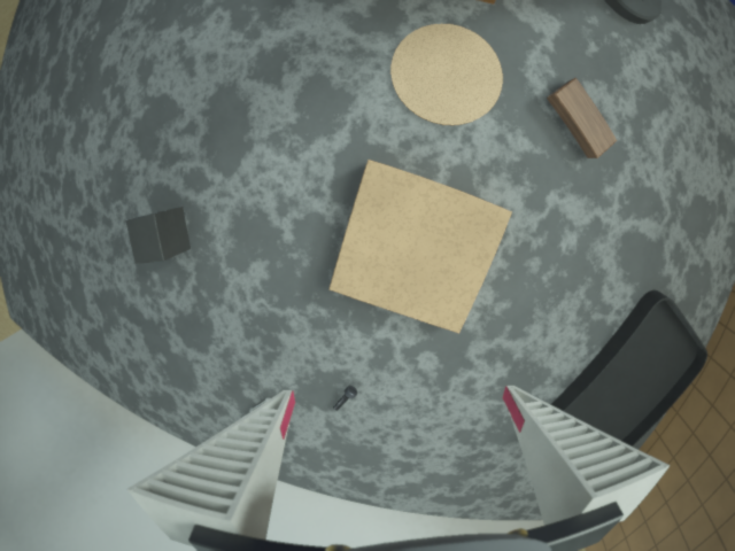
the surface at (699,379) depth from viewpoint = 29 cm
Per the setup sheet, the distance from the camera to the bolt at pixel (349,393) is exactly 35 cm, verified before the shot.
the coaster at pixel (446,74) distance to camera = 24 cm
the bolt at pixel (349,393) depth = 35 cm
